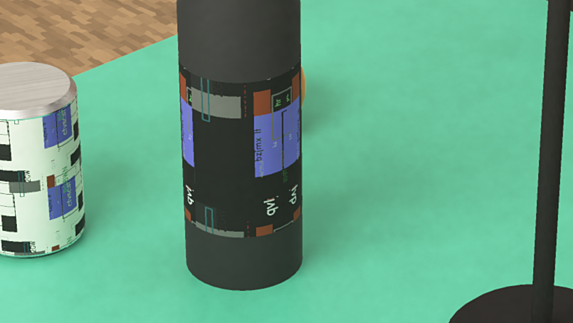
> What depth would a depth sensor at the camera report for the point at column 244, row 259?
4.9 ft.
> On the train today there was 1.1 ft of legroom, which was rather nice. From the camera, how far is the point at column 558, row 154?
4.4 ft.
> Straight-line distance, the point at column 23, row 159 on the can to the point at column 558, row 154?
1.2 ft.
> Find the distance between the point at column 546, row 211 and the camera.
4.5 ft.
